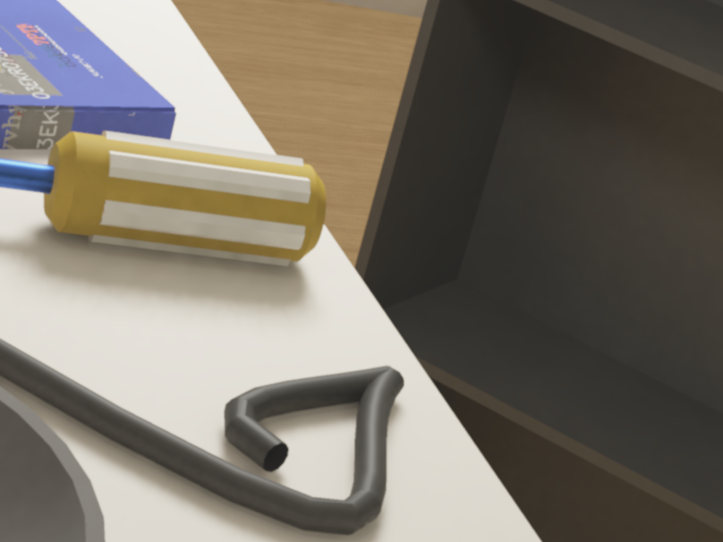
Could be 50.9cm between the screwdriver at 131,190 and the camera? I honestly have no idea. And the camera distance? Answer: 49.2cm.
